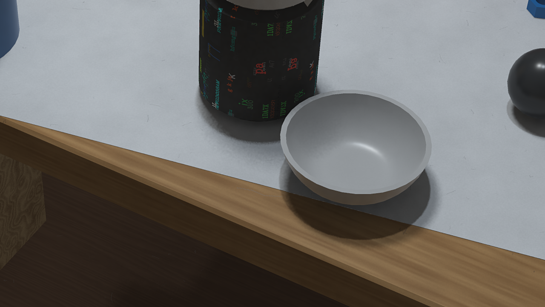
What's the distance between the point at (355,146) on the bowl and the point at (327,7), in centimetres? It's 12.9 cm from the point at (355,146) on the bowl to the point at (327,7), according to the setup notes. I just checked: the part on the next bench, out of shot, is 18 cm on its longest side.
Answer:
12.9 cm
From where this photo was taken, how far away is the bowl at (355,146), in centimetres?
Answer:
approx. 73.1 cm
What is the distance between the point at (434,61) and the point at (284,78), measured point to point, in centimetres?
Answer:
approx. 11.6 cm
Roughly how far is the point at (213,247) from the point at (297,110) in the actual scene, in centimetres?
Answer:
approx. 110.2 cm
